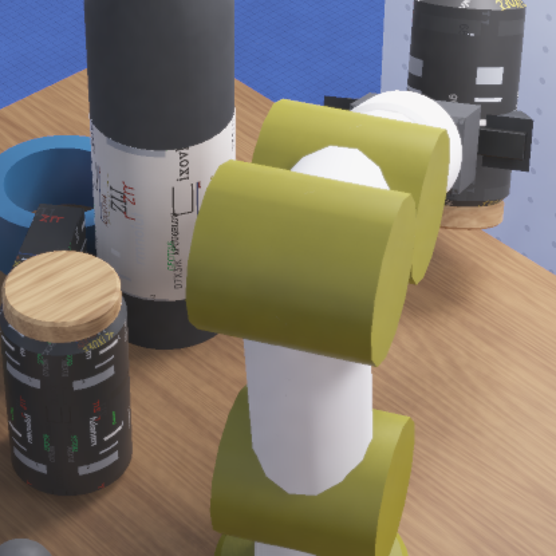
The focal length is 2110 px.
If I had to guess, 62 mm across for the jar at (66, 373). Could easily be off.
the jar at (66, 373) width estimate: 70 mm
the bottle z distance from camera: 1219 mm
